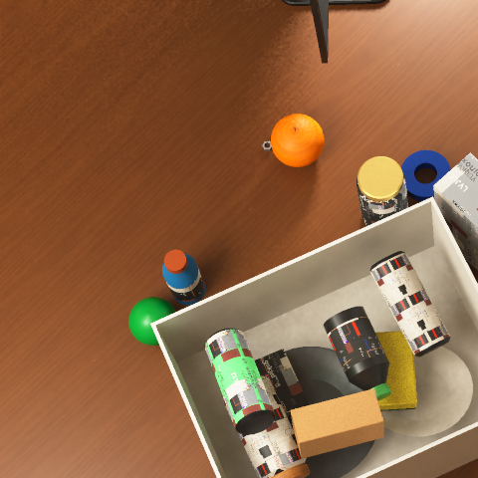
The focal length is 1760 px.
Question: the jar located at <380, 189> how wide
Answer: around 0.07m

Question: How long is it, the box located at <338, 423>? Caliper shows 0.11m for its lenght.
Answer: 0.11m

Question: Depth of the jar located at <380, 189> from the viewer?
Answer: around 2.3m

